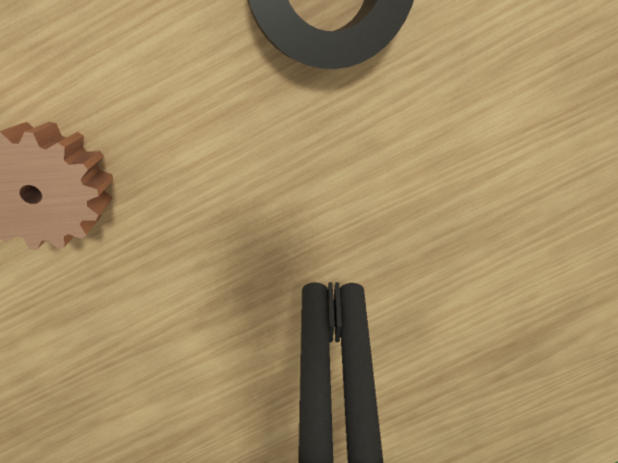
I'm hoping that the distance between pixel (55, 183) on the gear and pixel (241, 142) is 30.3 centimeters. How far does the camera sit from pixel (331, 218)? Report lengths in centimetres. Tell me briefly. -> In camera coordinates, pixel (331, 218) has a depth of 18 centimeters.
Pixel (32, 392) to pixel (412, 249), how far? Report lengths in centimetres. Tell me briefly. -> Between pixel (32, 392) and pixel (412, 249), the distance is 19.9 centimeters.
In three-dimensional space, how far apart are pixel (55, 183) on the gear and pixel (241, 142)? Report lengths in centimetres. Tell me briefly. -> From pixel (55, 183) on the gear to pixel (241, 142) it is 6.7 centimeters.
